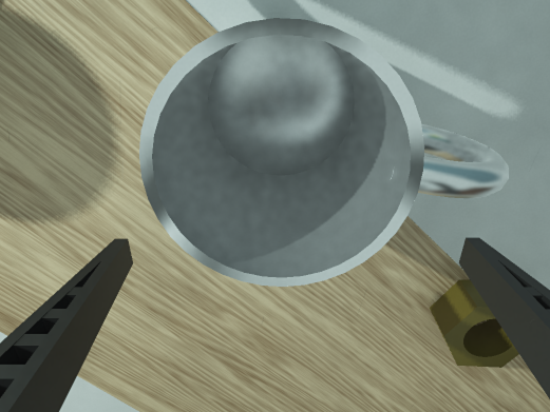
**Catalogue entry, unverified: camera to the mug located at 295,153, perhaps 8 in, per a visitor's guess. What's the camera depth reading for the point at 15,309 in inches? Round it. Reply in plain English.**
The point at 15,309 is at a depth of 8 in.

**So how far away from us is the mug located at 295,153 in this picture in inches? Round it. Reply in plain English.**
The range from the camera to the mug located at 295,153 is 6 in.

